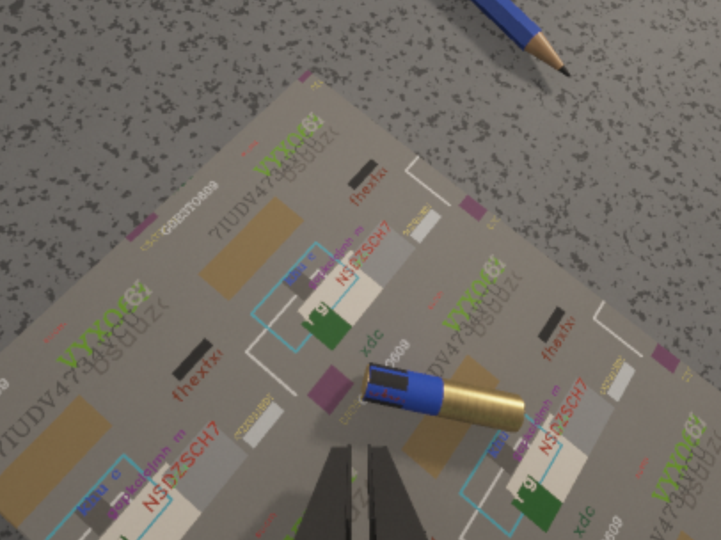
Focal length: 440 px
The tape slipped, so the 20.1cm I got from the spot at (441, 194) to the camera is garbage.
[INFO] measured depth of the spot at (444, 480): 12.6cm
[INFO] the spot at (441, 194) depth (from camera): 14.7cm
